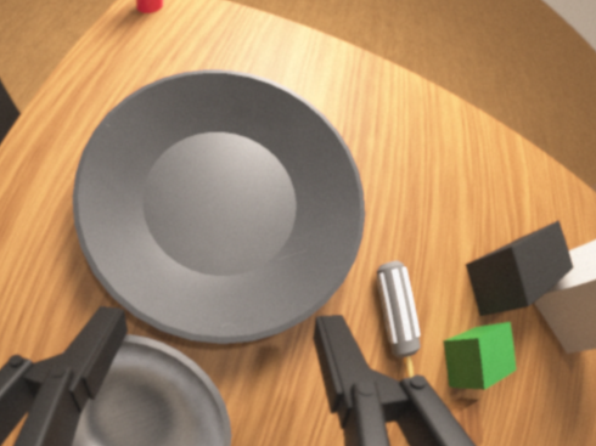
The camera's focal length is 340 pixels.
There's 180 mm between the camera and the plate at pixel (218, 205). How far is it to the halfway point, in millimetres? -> 90
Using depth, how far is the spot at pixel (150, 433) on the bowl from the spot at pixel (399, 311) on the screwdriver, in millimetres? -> 144
